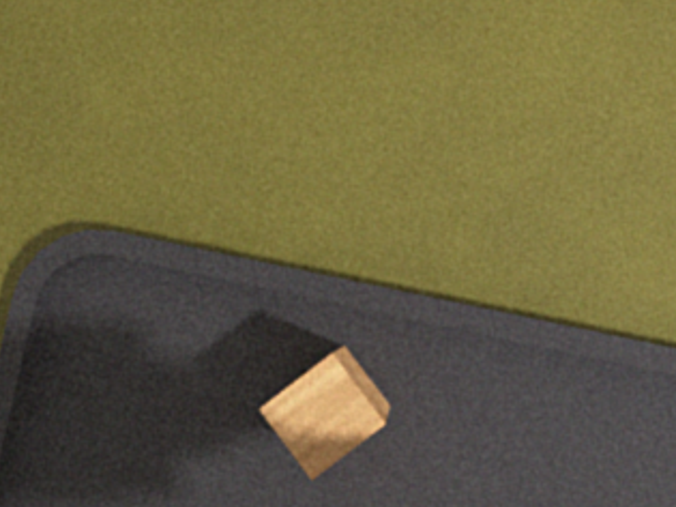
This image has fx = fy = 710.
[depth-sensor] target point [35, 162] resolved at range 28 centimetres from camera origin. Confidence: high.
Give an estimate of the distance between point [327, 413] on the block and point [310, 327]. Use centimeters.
5
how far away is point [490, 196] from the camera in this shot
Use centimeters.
26
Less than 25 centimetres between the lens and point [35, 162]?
No
